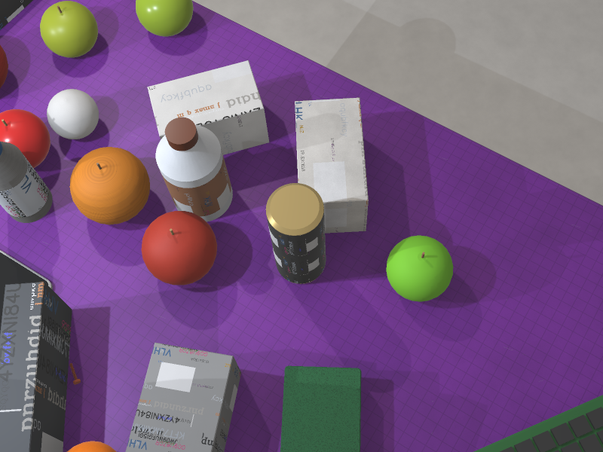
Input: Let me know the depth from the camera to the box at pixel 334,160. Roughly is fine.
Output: ~78 cm.
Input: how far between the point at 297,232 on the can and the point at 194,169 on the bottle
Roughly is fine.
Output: ~13 cm.
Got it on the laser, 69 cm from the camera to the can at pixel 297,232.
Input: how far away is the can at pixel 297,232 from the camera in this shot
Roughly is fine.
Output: 69 cm.
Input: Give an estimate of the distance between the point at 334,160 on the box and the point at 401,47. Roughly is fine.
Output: ~107 cm.
